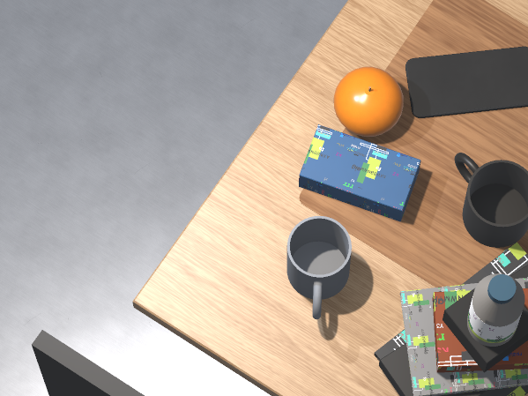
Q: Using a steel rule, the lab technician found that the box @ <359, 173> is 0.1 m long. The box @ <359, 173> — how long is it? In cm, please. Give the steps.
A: Real size ~ 10.0 cm (your figure)
So the length is 10.0 cm.
